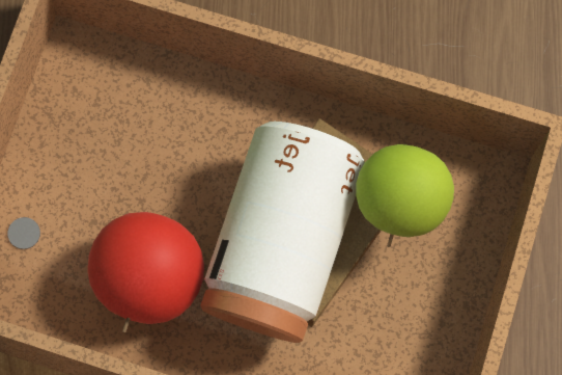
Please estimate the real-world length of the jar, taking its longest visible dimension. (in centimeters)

13.9 cm

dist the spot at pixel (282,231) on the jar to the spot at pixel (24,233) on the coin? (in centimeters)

20.2 cm

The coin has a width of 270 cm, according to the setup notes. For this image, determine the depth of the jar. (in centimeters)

109.6 cm

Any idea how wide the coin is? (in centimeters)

270 cm can't be right. It looks like about 2.2 cm.

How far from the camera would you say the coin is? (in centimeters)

119.4 cm

